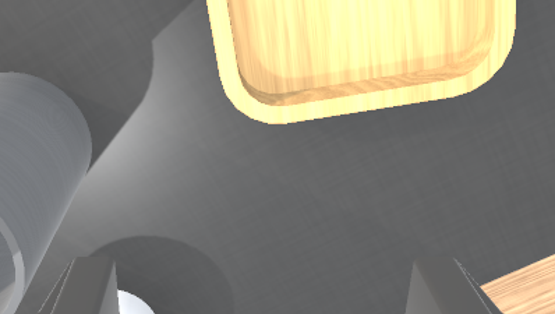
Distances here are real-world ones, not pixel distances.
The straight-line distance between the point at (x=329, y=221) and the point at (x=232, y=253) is 0.054 metres.
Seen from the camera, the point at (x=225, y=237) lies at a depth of 0.294 metres.
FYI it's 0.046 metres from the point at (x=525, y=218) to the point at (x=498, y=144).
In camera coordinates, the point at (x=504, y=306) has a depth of 1.277 metres.
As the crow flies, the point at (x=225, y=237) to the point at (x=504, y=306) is 1.142 metres.
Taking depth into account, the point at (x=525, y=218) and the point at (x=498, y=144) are 0.046 metres apart.
